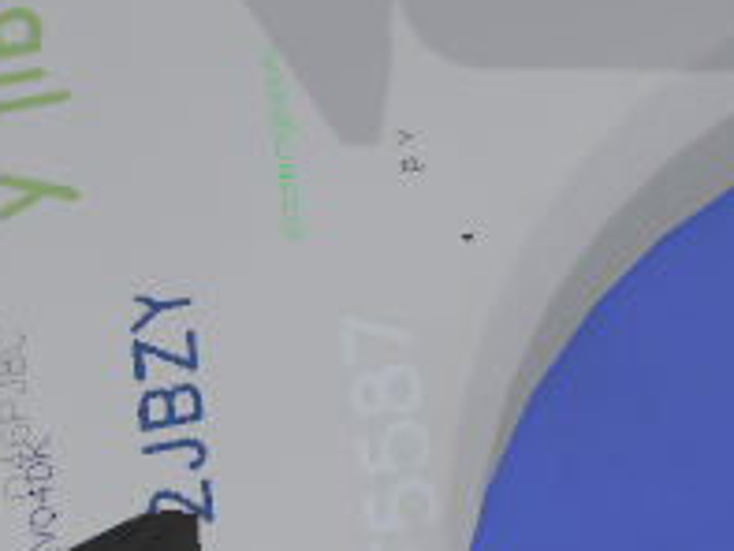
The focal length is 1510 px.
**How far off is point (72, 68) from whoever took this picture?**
26.5 cm

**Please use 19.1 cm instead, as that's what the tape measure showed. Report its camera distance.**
19.1 cm

